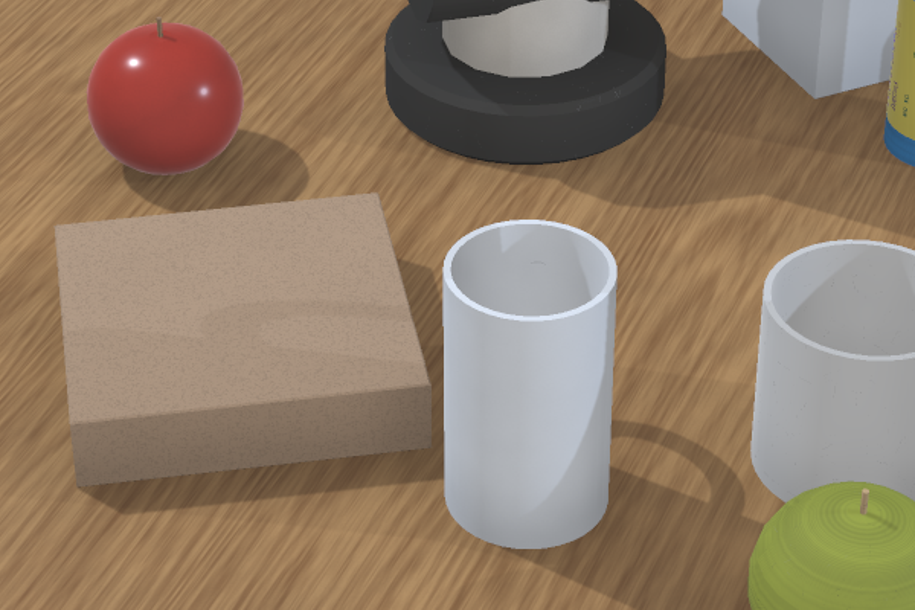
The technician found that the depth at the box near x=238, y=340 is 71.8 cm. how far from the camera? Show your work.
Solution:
Distance ≈ 71.8 cm (your figure)
So the depth is 71.8 cm.
